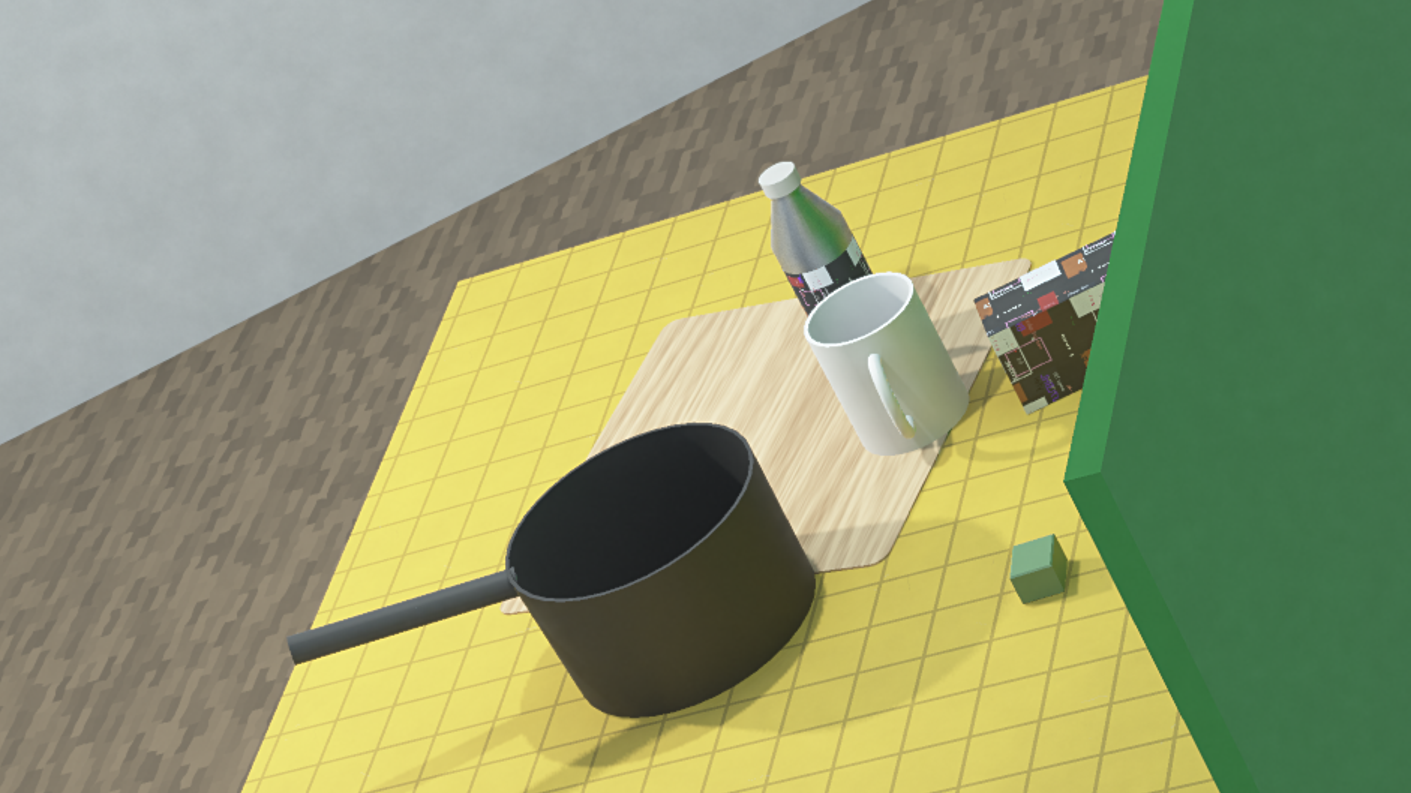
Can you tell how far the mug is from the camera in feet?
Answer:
10 feet.
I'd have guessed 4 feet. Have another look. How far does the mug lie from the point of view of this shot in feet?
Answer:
10 feet.
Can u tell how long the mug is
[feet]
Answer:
0.5 feet.
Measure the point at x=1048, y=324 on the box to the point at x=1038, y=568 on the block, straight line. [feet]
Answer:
0.8 feet.
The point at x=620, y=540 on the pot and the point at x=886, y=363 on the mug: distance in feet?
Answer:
0.8 feet.
